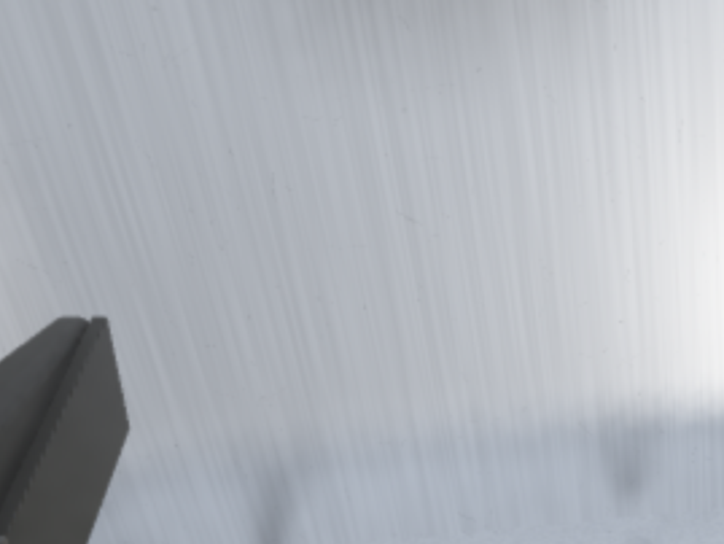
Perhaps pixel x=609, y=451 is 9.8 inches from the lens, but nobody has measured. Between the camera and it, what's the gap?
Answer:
8.1 inches
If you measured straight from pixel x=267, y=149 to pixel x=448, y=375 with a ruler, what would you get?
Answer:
2.1 inches
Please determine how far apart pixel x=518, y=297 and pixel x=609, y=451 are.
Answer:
1.5 inches
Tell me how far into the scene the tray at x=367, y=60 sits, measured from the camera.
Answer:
6.7 inches
